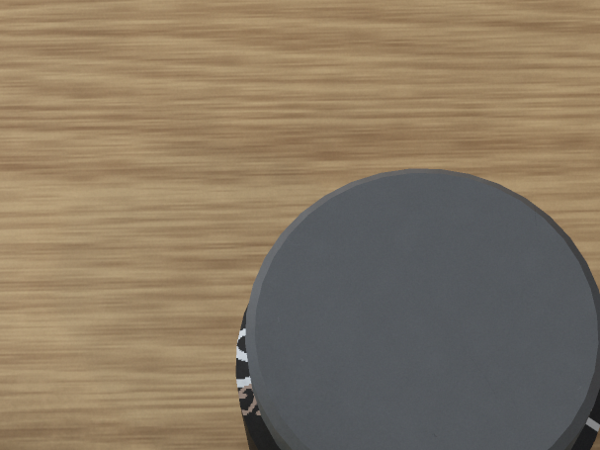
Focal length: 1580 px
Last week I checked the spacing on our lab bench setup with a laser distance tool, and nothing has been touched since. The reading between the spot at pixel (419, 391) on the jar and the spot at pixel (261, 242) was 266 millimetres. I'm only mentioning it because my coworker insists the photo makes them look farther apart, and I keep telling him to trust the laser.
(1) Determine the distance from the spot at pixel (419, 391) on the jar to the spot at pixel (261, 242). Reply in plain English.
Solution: I get 266 millimetres.
